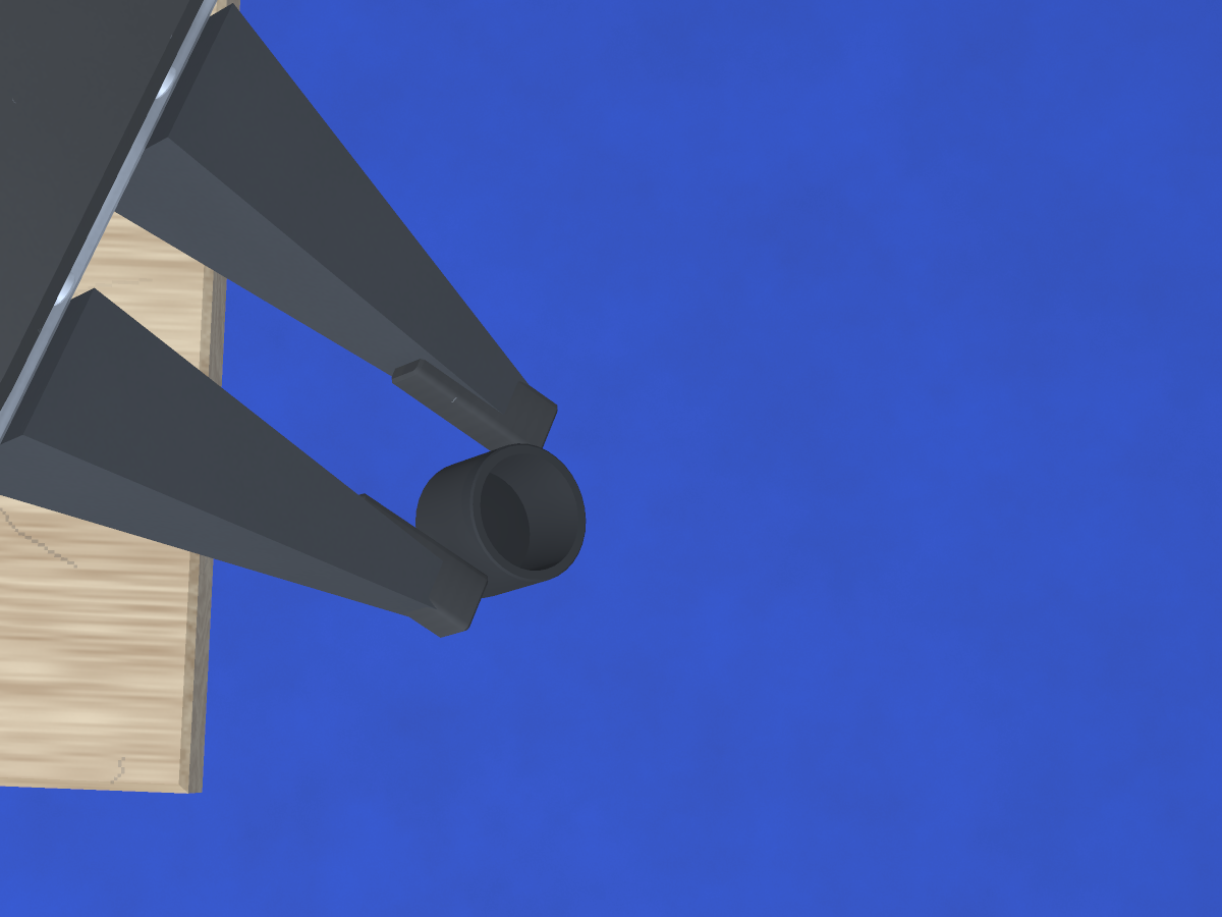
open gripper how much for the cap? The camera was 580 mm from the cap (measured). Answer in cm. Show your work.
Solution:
Depth ≈ 58.0 cm (as stated)
Endpoints: (438, 542), (581, 494)
Apparent span = √((581 − 438)² + (542 − 494)²) = 151 px
Focal length ≈ 3610 px
True span = depth × apparent span / focal length = 58.0 × 151 / 3610 = 2.4 cm
